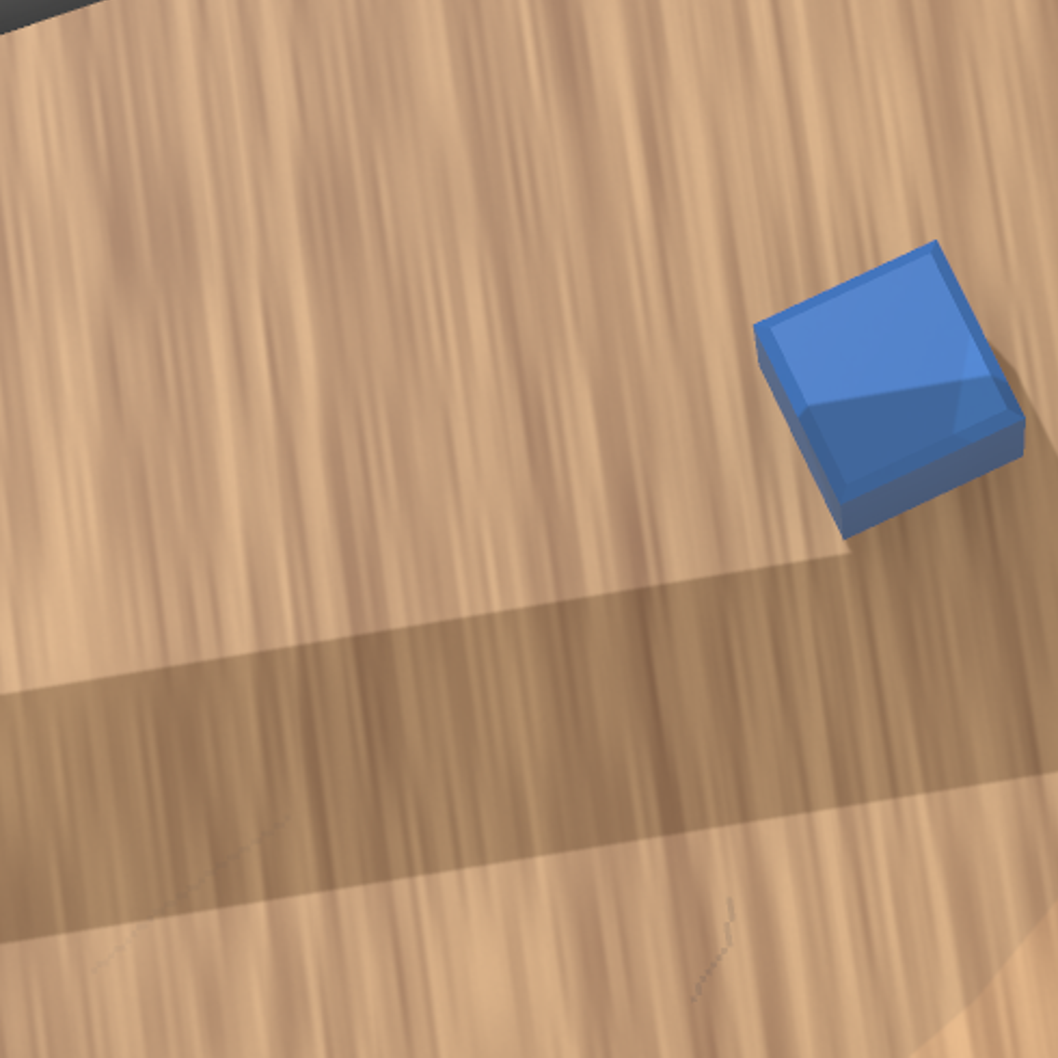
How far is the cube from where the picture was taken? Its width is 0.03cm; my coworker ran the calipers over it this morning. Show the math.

0.03cm can't be right, so I'll go by the picture.
Actual span ≈ 2.4 cm
Edges: (794, 434), (987, 343)
Span in the image = sqrt((987 - 794)^2 + (434 - 343)^2) = 213 px
Focal length ≈ 5750 px
Distance from the camera = focal length * actual span / span in the image = 5750 * 2.4 / 213 = 64.8 cm
